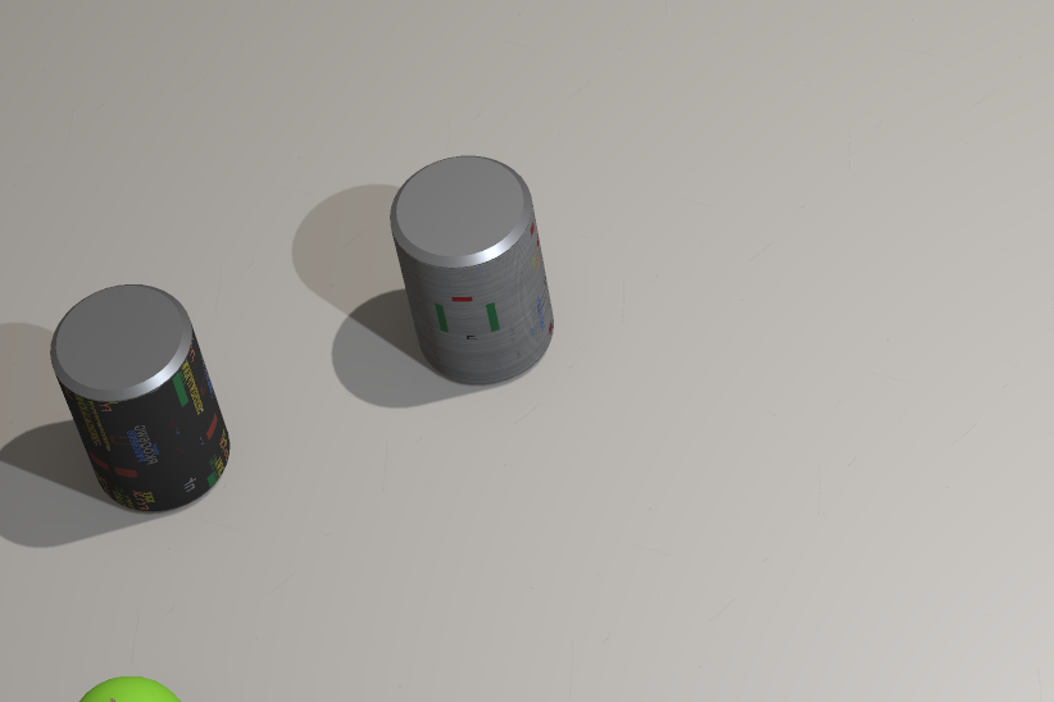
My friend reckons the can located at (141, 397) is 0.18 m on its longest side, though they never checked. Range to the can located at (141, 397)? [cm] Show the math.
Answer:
Real size ≈ 12.5 cm
Edge pixels: (100, 291), (185, 504)
Apparent size = √((185 − 100)² + (504 − 291)²) = 229 px
Focal length ≈ 3080 px
Depth = focal length × real size ÷ apparent size = 3080 × 12.5 ÷ 229 = 168.1 cm
